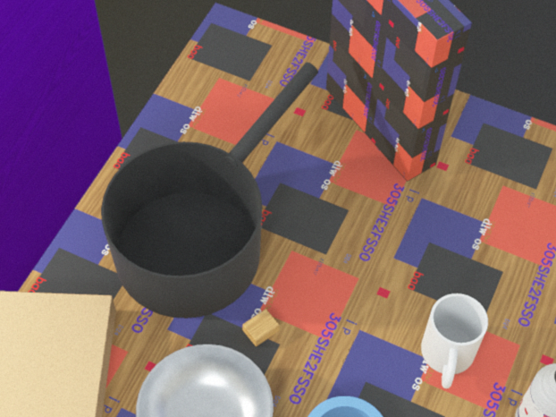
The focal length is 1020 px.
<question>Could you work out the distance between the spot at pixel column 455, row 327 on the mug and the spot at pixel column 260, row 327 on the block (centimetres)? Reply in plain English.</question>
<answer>They're about 25 centimetres apart.</answer>
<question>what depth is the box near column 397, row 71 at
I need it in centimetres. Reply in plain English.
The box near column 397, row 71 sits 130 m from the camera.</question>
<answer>About 130 centimetres, going by the photo. Is 130 m a typo?</answer>
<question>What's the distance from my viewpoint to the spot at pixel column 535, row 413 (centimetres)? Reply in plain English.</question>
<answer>117.7 centimetres.</answer>
